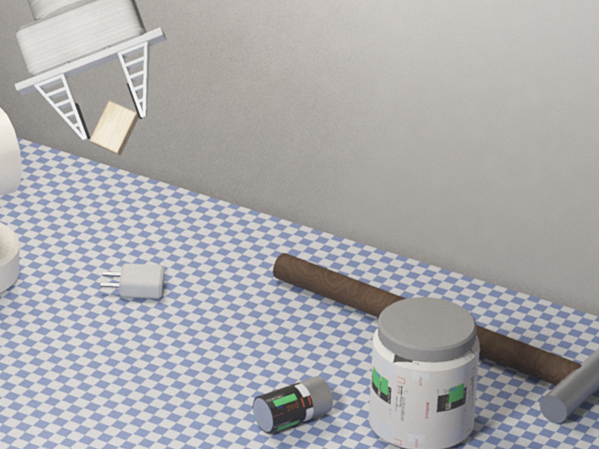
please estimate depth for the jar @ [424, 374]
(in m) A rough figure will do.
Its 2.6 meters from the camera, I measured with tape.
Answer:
It's 2.6 meters.
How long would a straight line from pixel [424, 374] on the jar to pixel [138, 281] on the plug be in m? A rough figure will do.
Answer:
It comes to 0.4 meters.
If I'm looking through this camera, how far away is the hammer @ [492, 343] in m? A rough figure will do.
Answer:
2.8 meters from the camera.
